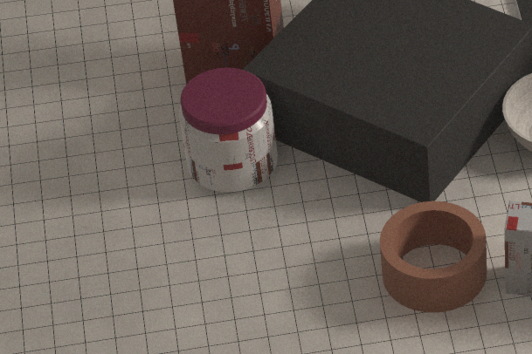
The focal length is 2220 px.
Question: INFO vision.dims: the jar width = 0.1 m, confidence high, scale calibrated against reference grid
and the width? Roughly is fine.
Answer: 0.1 m

